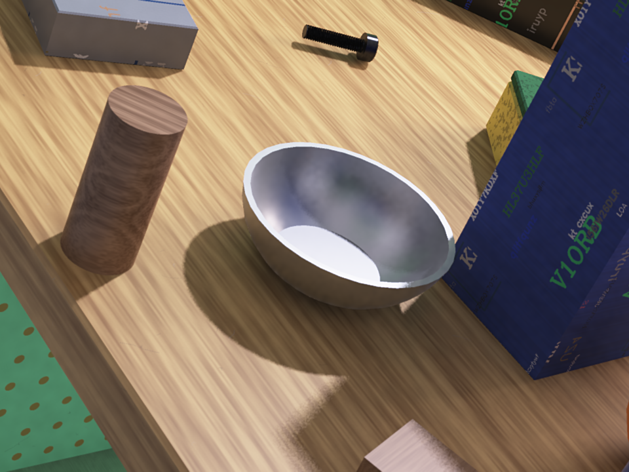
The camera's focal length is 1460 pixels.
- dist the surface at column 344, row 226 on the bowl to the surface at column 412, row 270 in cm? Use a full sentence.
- From the surface at column 344, row 226 on the bowl to the surface at column 412, row 270 it is 4 cm.
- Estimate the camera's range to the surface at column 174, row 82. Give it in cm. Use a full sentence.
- The distance from the camera to the surface at column 174, row 82 is 70.7 cm.
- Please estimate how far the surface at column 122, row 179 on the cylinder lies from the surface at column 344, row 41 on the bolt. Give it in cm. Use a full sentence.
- The distance from the surface at column 122, row 179 on the cylinder to the surface at column 344, row 41 on the bolt is 26.9 cm.
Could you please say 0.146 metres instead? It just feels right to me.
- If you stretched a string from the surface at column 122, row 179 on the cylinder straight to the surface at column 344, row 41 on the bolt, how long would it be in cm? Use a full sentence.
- Between the surface at column 122, row 179 on the cylinder and the surface at column 344, row 41 on the bolt, the distance is 26.9 cm.
